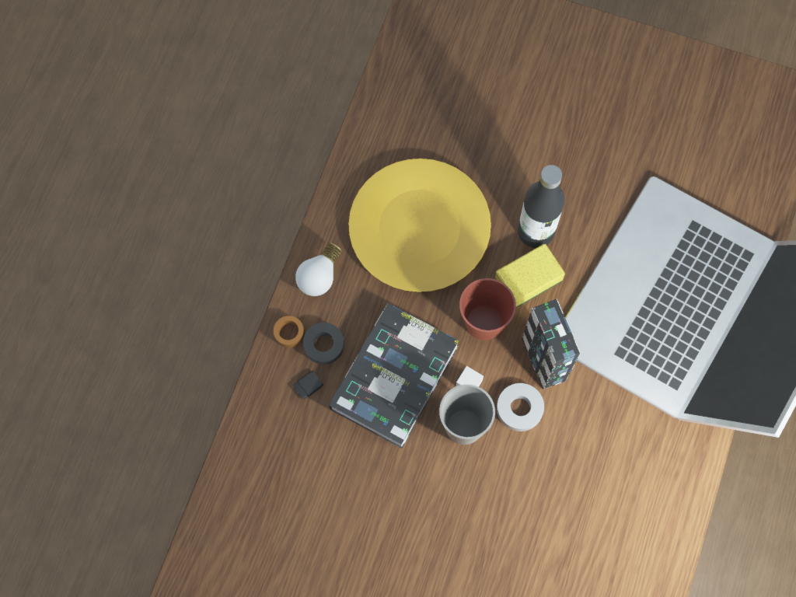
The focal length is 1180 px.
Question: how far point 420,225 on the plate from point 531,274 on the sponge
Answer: about 0.2 m

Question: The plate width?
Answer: about 0.23 m

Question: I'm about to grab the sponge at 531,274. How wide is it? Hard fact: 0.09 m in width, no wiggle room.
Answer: 0.09 m

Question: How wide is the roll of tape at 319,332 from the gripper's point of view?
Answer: about 0.07 m

